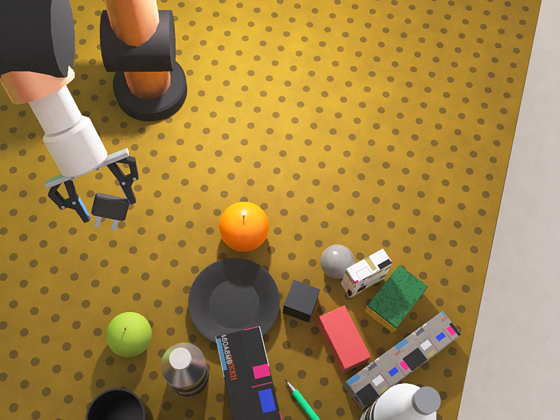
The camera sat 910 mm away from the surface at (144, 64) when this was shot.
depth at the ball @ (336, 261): 893 mm.
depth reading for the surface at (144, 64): 910 mm.
